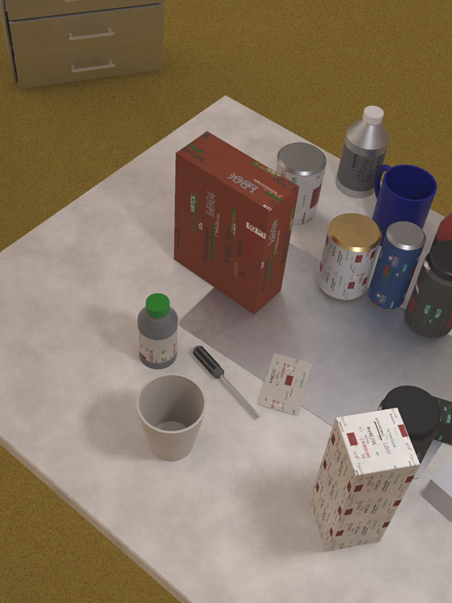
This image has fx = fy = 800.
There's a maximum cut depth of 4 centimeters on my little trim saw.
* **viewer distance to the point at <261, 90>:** 300 centimeters
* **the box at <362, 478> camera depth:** 79 centimeters
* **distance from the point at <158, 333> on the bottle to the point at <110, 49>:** 213 centimeters
